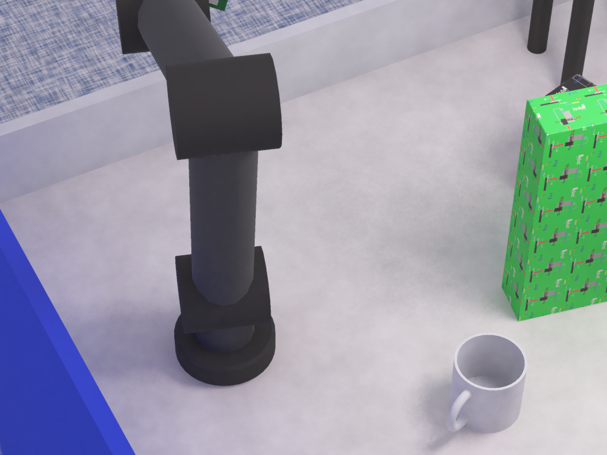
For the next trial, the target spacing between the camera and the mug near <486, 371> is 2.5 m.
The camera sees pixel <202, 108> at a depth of 1.5 m.
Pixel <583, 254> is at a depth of 2 m.
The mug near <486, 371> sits 2 m from the camera.
